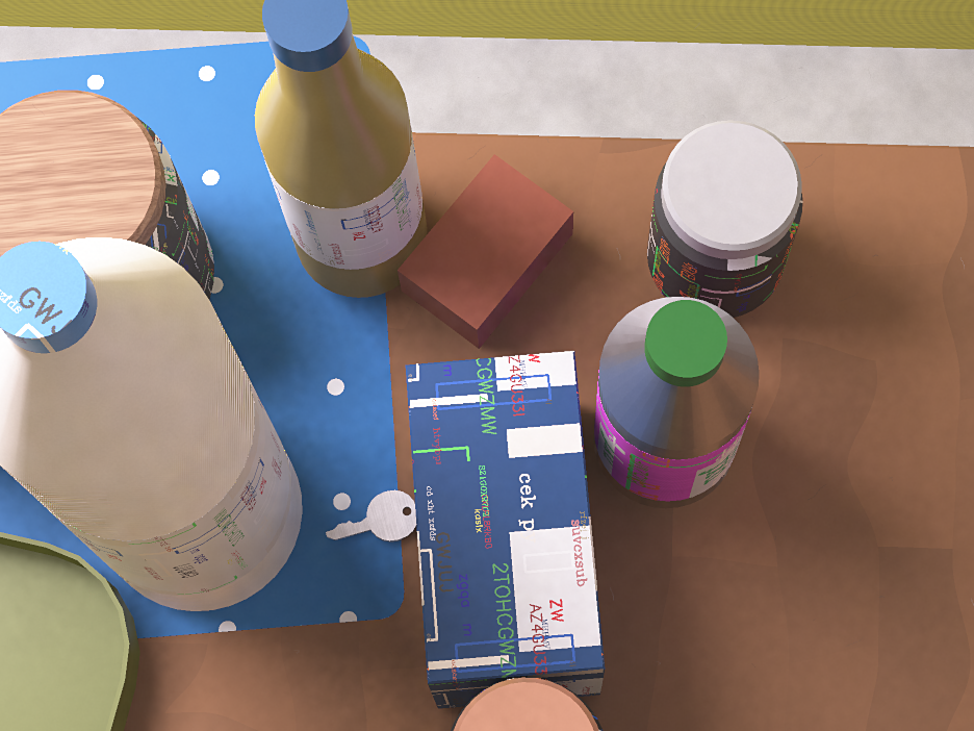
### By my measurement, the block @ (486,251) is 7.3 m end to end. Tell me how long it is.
7.3 m can't be right. It looks like about 7.3 cm.

